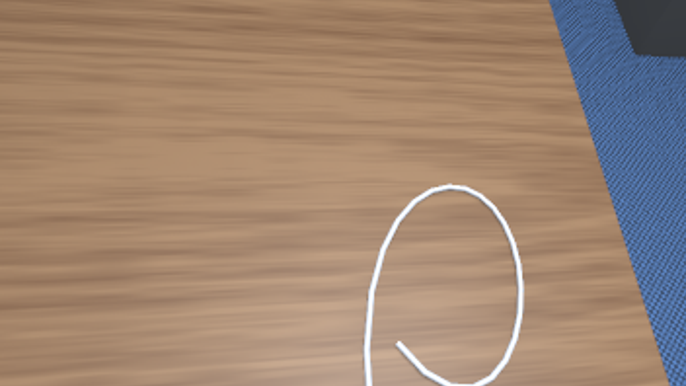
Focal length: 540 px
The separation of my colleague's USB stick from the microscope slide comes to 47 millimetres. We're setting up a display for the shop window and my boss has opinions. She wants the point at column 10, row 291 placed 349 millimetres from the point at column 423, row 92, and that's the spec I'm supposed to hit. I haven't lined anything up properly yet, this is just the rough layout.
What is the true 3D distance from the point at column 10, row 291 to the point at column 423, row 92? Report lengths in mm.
286 millimetres
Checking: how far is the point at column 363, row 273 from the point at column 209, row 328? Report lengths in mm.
92 millimetres
